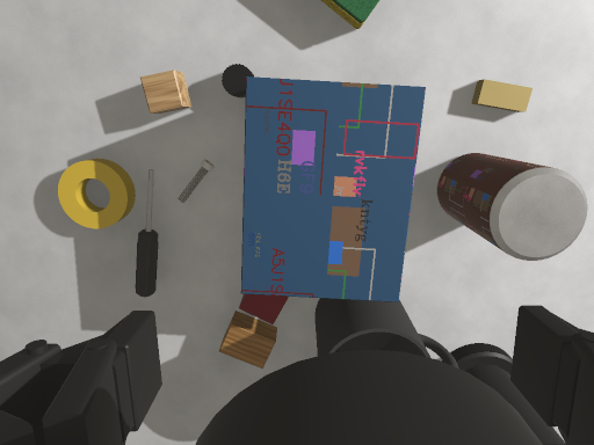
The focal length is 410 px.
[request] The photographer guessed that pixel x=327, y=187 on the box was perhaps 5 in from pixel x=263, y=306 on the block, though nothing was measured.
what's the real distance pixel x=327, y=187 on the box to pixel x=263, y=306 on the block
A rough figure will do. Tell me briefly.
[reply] About 6 in, straight-line.
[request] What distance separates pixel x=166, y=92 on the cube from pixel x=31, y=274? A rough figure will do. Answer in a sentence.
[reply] I get 9 in.
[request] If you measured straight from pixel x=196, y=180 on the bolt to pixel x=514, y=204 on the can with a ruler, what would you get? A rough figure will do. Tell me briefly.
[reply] About 10 in, straight-line.
